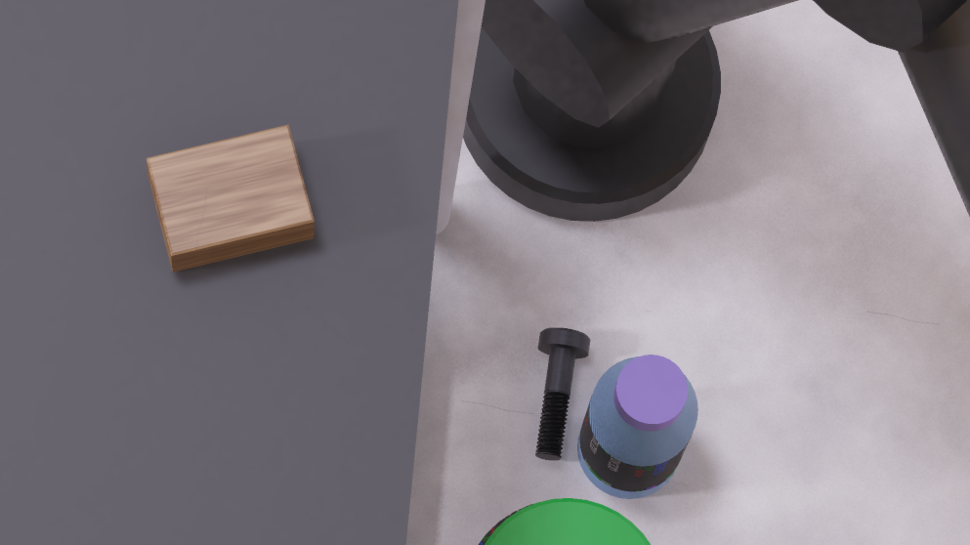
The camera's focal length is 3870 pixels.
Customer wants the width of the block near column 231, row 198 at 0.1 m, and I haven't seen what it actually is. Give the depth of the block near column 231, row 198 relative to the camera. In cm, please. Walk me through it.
Actual size ≈ 5.3 cm
Edge pixels: (158, 215), (303, 180)
Apparent size = √((303 - 158)² + (215 - 180)²) = 149 px
Distance = focal length × actual size / apparent size = 3870 × 5.3 / 149 = 137.7 cm
